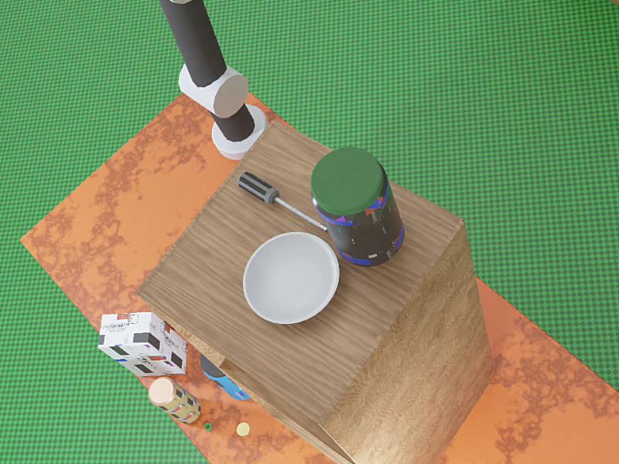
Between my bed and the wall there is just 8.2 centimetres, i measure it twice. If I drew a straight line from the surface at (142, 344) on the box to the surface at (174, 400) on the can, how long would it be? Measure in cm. The distance from the surface at (142, 344) on the box to the surface at (174, 400) on the can is 11.4 centimetres.
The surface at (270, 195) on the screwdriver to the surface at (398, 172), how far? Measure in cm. The vector from the surface at (270, 195) on the screwdriver to the surface at (398, 172) has a length of 163.6 centimetres.
